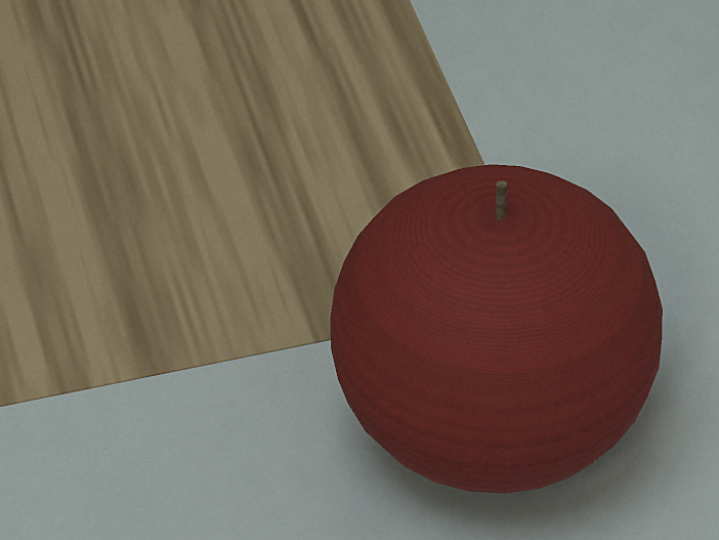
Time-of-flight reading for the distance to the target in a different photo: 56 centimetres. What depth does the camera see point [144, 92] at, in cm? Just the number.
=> 80
